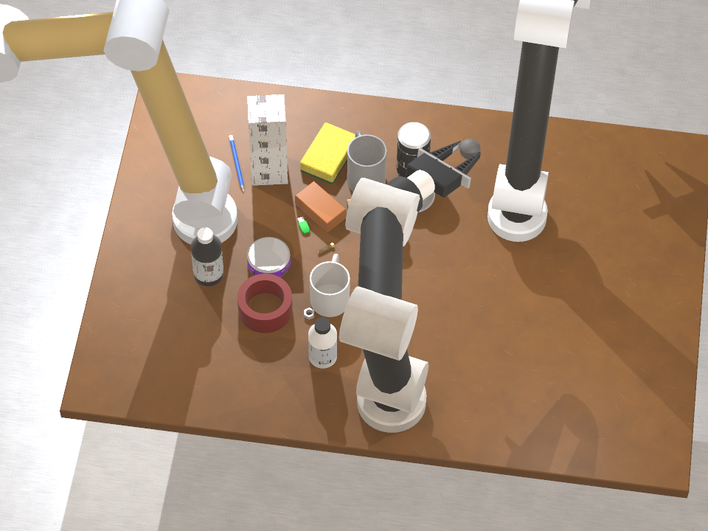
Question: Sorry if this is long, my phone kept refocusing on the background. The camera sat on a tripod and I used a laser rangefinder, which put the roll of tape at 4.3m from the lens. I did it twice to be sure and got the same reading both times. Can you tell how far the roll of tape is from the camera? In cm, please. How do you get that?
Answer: Distance from the camera ≈ 430.0 cm (from the question)
There's nothing to calculate: the depth is 430.0 cm.
